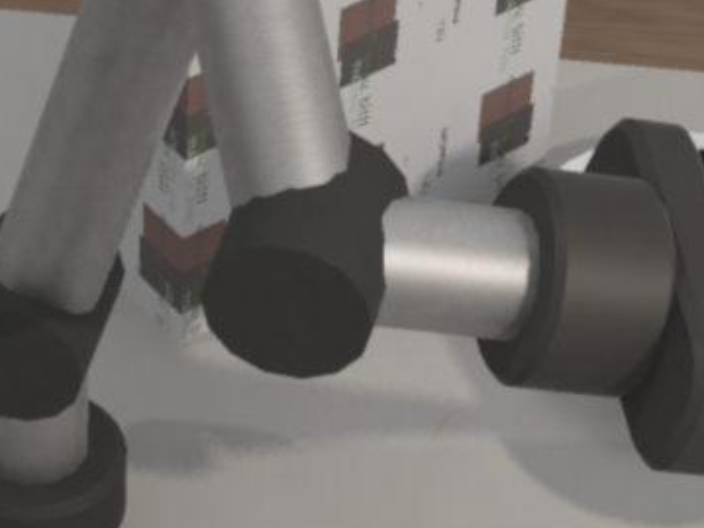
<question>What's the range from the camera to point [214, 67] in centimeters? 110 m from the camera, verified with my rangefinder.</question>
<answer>I think there's been a mix-up: it looks like 105.4 centimetres, not 110 m.</answer>
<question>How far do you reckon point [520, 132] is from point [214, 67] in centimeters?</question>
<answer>I get 41.1 centimetres.</answer>
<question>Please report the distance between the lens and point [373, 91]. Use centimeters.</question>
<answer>Maybe 136.3 centimetres.</answer>
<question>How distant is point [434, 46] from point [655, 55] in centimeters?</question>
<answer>I'd say 154.3 centimetres.</answer>
